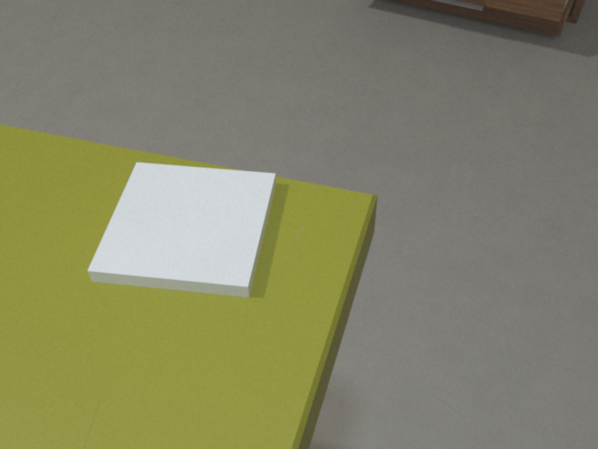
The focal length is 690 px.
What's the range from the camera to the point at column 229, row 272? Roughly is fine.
11 in
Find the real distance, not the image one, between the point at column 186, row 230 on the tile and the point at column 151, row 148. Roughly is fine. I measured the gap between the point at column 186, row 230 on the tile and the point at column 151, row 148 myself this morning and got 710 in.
About 42 in, going by the photo. Is 710 in a typo?
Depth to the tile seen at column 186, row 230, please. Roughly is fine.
12 in
